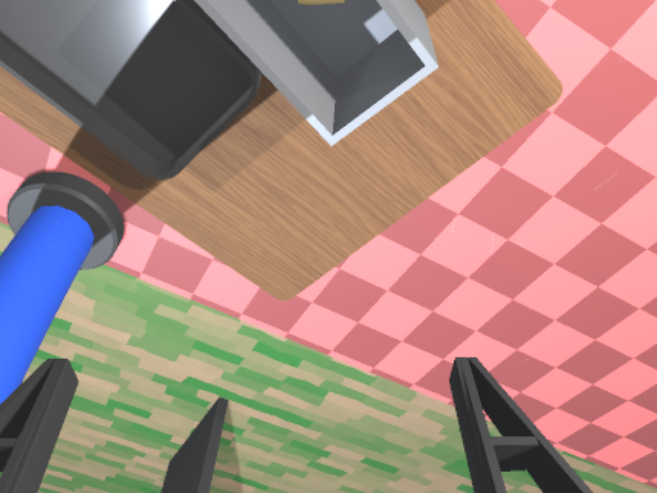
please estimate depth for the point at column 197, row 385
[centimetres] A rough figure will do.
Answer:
163
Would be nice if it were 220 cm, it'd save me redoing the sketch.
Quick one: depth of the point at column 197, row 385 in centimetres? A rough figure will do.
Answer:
163
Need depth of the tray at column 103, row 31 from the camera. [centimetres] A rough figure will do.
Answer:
36
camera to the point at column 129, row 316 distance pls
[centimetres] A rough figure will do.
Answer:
145
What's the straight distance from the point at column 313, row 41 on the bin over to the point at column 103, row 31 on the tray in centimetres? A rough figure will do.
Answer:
14
